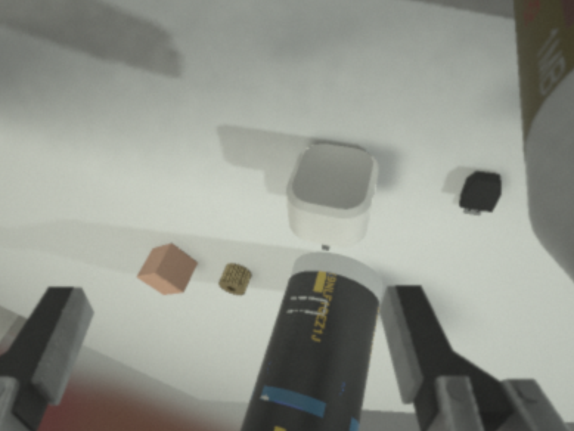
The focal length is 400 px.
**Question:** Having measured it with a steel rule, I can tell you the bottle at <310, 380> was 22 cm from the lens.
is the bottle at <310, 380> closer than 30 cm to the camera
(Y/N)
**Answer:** Y

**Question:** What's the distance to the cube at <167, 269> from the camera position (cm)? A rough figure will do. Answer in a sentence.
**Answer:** The depth at the cube at <167, 269> is 32 cm.

